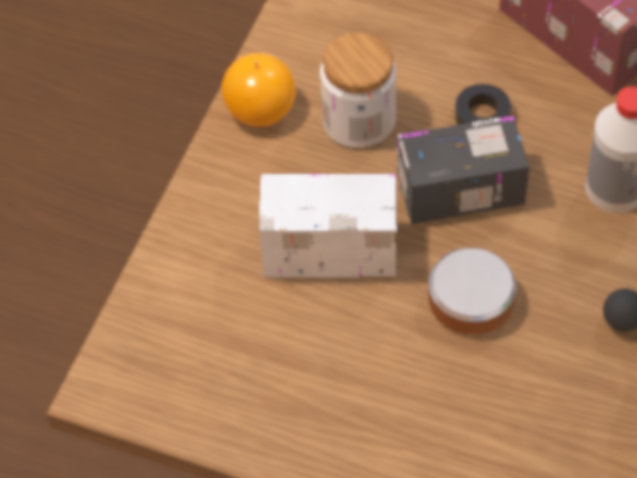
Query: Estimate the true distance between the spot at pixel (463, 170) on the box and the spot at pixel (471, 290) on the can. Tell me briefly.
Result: 0.13 metres or so.
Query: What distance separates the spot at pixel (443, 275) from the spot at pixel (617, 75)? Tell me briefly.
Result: Around 0.32 metres.
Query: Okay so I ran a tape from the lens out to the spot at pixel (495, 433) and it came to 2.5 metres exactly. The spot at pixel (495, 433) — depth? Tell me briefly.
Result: That's given as 2.5 metres.
